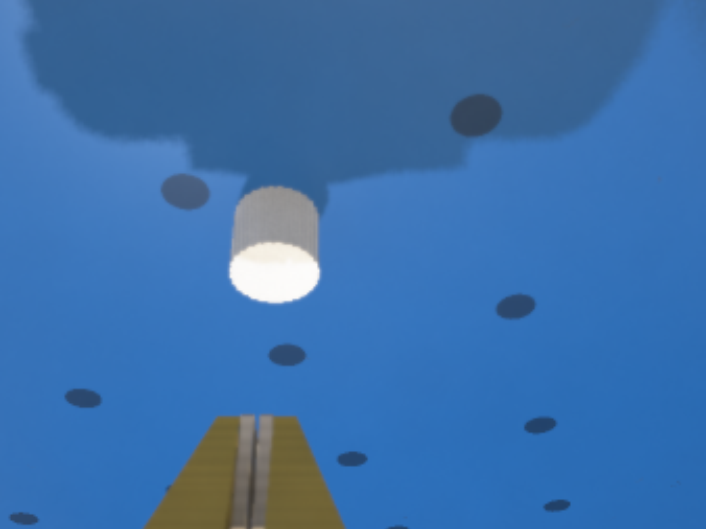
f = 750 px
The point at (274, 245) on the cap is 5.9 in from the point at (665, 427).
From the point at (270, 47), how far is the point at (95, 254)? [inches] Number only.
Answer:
2.5
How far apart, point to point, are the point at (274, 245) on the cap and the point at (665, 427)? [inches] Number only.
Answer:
5.9
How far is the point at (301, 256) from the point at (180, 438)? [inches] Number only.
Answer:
4
